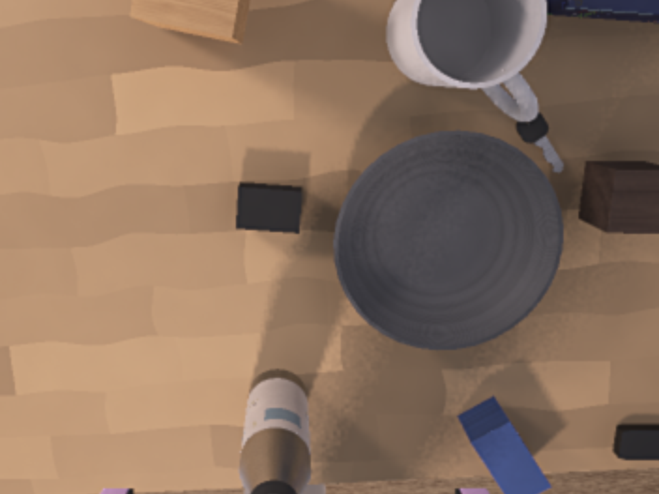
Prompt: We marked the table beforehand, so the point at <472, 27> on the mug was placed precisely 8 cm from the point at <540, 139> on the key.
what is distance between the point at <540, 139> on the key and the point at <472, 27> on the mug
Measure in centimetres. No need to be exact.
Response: 8 cm.

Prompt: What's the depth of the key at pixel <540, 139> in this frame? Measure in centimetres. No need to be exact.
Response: About 38 cm.

